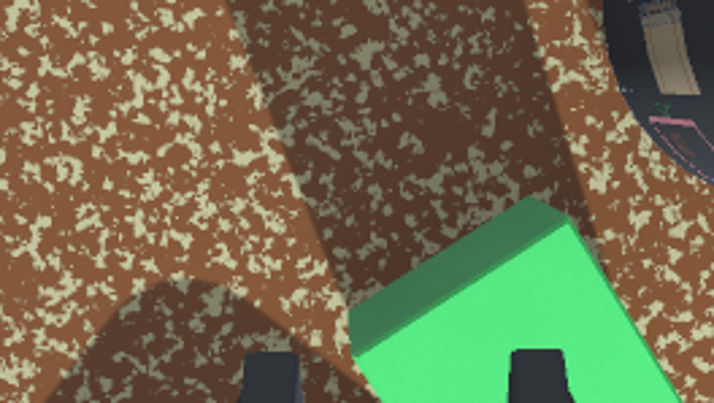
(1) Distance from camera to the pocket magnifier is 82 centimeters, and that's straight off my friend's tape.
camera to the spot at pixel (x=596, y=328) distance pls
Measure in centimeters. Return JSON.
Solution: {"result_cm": 20.3}
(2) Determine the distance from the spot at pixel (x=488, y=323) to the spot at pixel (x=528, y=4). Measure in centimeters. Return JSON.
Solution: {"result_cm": 6.7}
